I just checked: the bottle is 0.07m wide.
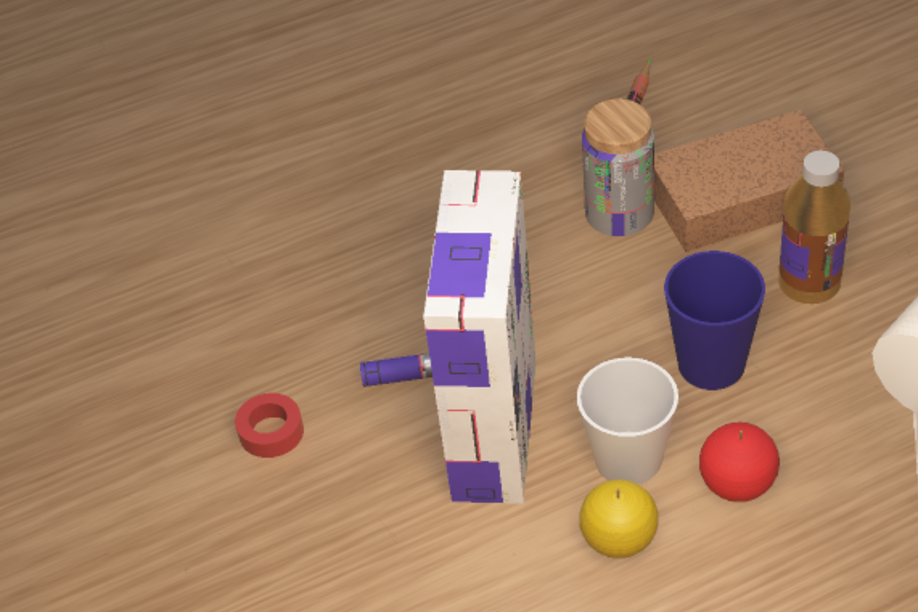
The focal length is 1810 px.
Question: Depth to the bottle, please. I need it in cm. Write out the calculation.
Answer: Actual size ≈ 7.0 cm, as given
Edges: (783, 223), (846, 230)
Size in pixels = sqrt((846 - 783)^2 + (230 - 223)^2) = 63 px
Depth = focal length * actual size / size in pixels = 1810 * 7.0 / 63 = 201.1 cm
